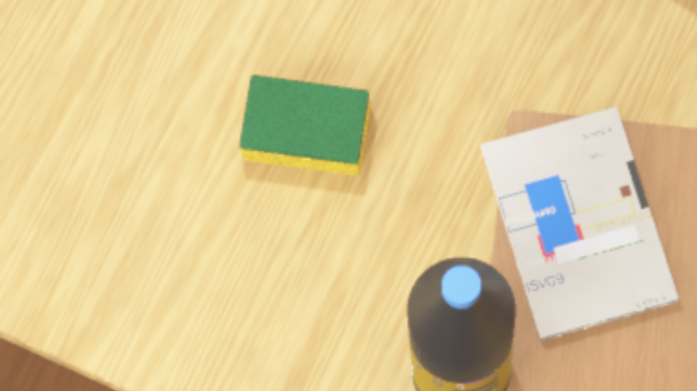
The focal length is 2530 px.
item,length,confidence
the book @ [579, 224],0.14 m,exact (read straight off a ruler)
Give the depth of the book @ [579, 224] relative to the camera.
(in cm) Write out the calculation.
Actual size = 14.0 cm (given)
Endpoints: (549, 125), (609, 320)
Size in pixels = sqrt((609 - 549)^2 + (320 - 125)^2) = 204 px
Depth = focal length * actual size / size in pixels = 2530 * 14.0 / 204 = 173.6 cm
